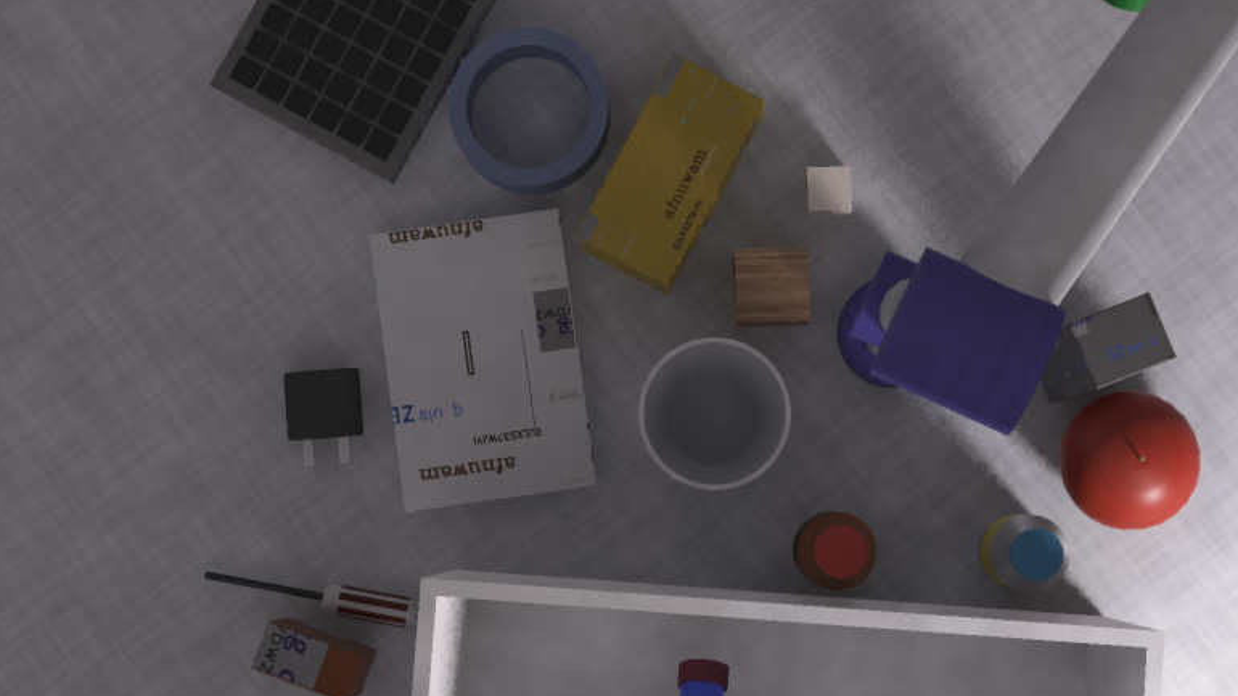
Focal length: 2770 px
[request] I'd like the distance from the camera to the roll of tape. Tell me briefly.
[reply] About 5.6 ft from the camera.
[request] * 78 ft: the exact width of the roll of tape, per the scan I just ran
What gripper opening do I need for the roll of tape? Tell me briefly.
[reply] Roughly 0.3 ft. The 78 ft figure must have the wrong number or unit.
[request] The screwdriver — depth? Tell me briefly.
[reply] It's 5.5 ft away.
